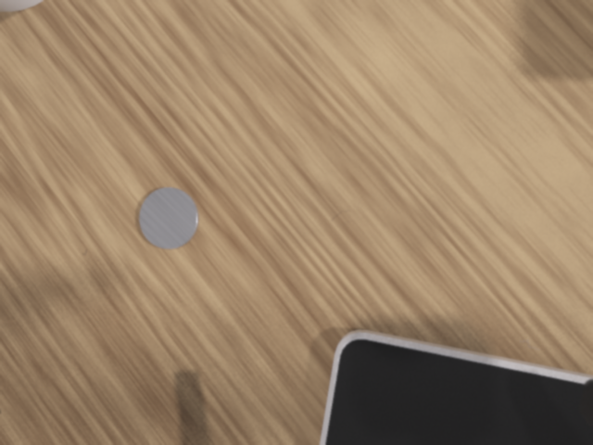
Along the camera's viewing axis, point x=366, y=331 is 18.9 centimeters out.
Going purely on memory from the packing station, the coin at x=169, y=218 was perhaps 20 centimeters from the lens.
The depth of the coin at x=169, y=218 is 20.5 centimeters.
